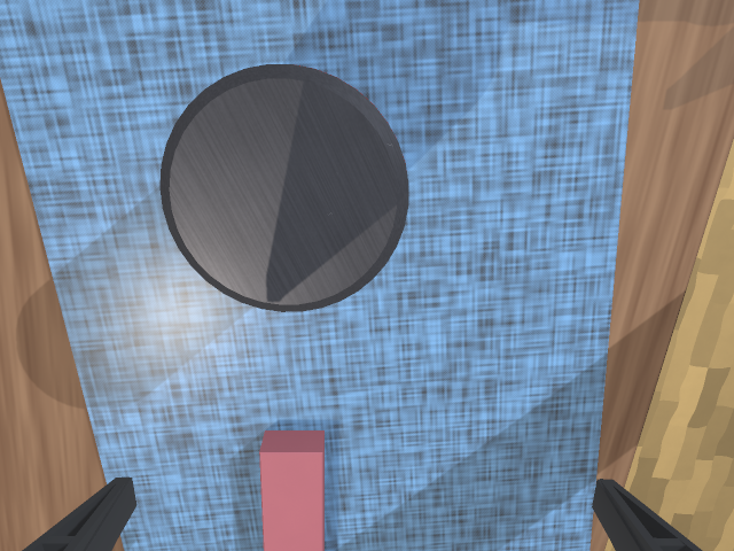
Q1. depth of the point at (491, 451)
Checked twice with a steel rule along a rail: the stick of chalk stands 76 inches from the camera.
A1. 12.2 inches

